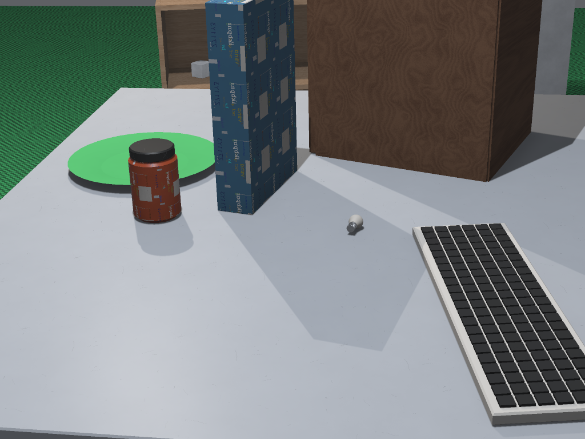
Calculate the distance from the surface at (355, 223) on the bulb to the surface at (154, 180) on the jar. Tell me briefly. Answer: It comes to 290 millimetres.
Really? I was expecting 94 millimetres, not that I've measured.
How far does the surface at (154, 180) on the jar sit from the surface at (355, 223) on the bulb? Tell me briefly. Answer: Straight line: 290 millimetres.
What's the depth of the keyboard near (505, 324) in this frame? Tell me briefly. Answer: Roughly 1032 millimetres.
